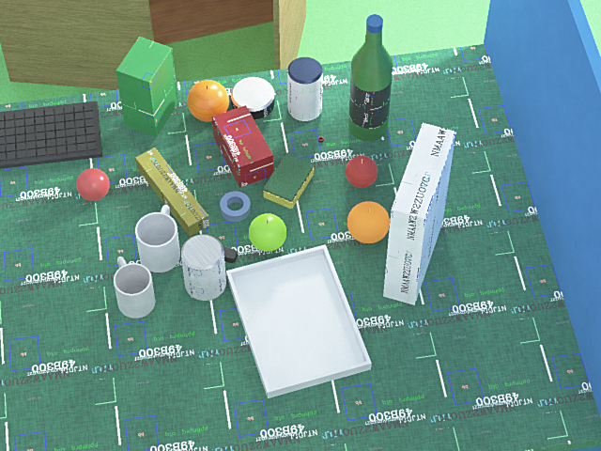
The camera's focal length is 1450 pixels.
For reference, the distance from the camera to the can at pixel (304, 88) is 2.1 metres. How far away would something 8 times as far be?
16.8 metres

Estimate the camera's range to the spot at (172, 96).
About 2.15 metres

